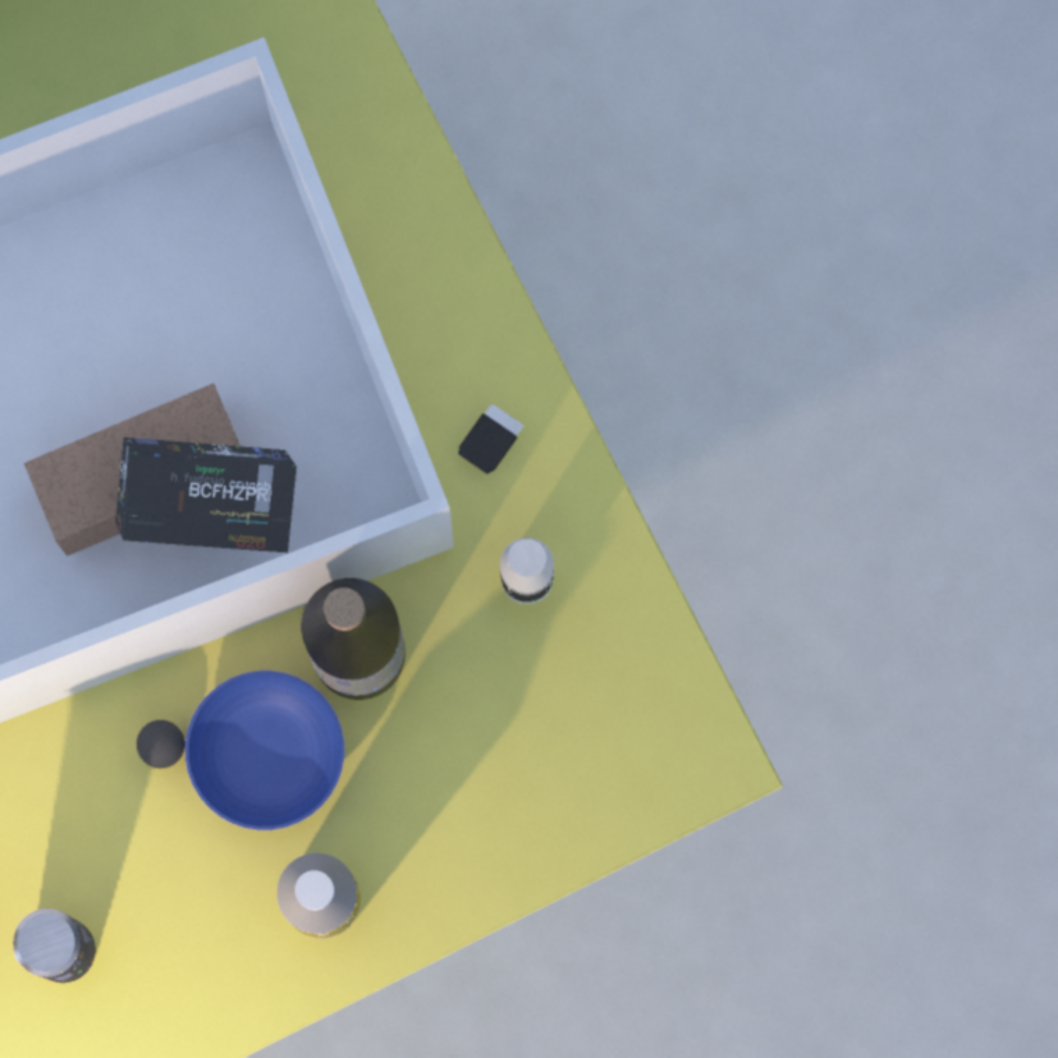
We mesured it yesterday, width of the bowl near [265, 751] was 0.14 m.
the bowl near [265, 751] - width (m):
0.14
